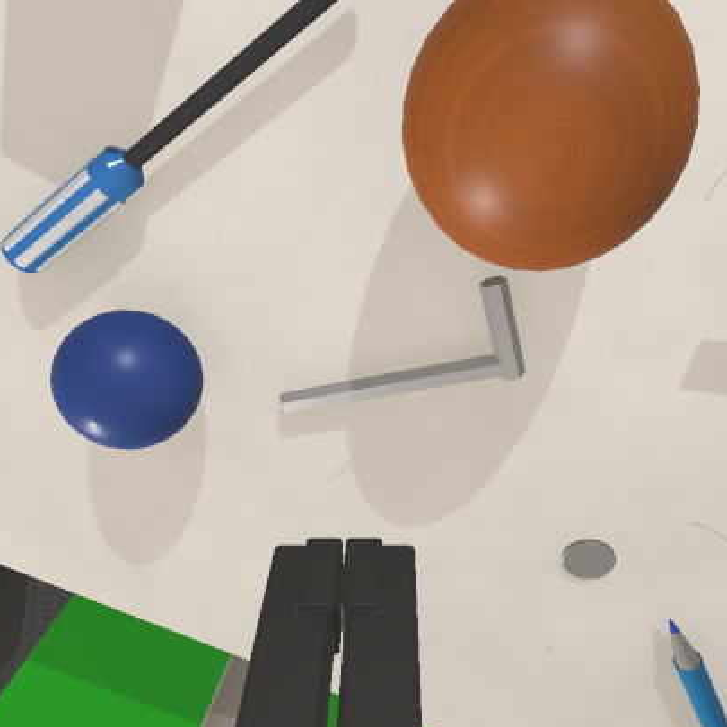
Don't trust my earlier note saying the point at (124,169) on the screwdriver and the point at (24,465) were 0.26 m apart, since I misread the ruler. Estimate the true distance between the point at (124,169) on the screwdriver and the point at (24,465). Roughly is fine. 0.14 m.
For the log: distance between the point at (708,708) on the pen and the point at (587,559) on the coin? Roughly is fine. 0.09 m.
